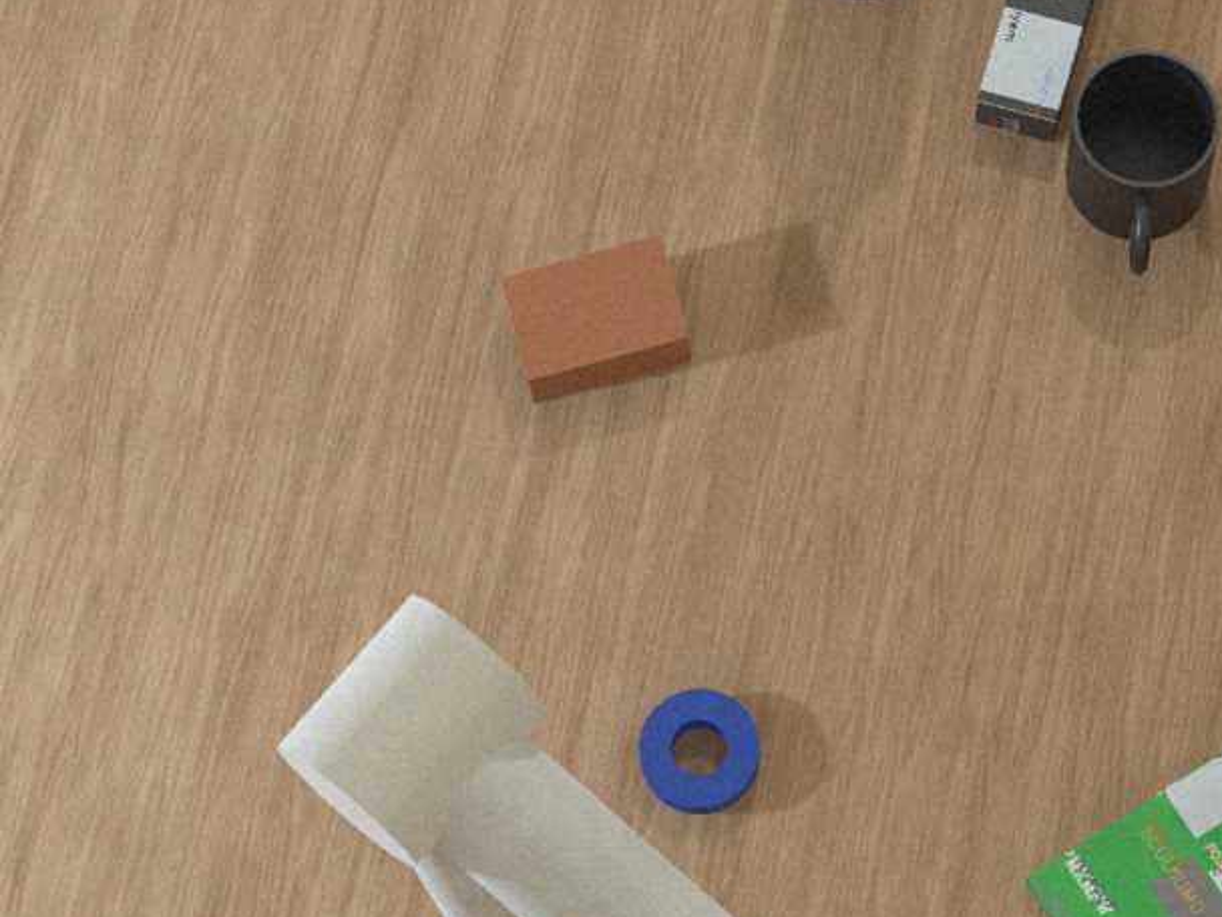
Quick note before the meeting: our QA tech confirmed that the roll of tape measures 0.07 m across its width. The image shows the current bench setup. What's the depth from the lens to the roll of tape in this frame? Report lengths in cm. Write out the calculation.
Real size ≈ 7.0 cm (given)
Opposite edges: (640, 751), (758, 751)
Size in pixels = 758 − 640 = 118 px
Focal length ≈ 4300 px
Depth = focal length × real size / size in pixels = 4300 × 7.0 / 118 = 255.1 cm
